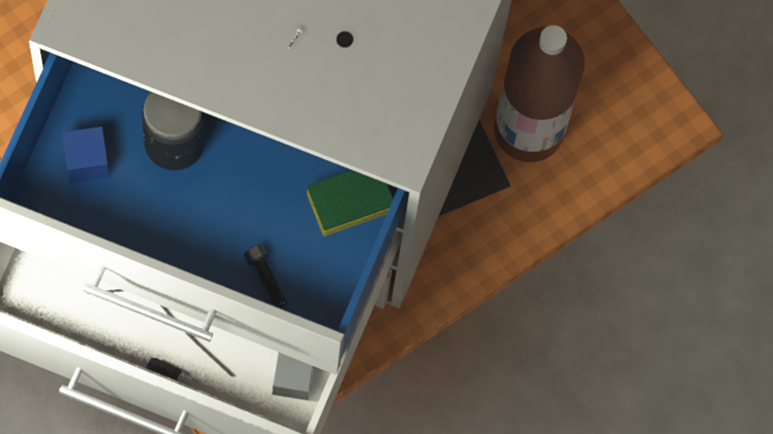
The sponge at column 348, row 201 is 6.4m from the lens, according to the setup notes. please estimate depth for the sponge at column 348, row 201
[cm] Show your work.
Distance from the camera ≈ 640.0 cm (your figure)
There's nothing to calculate: the depth is 640.0 cm.
